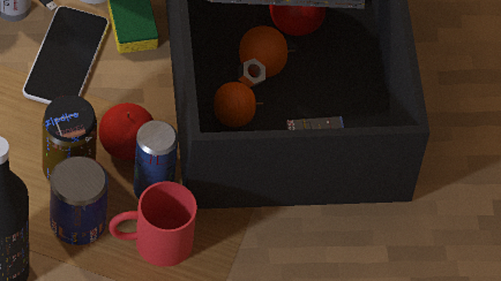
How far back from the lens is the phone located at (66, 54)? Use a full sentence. Measured from the camera, the phone located at (66, 54) is 303 cm away.
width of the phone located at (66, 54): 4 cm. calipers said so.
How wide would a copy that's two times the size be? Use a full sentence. It works out to 8 cm.
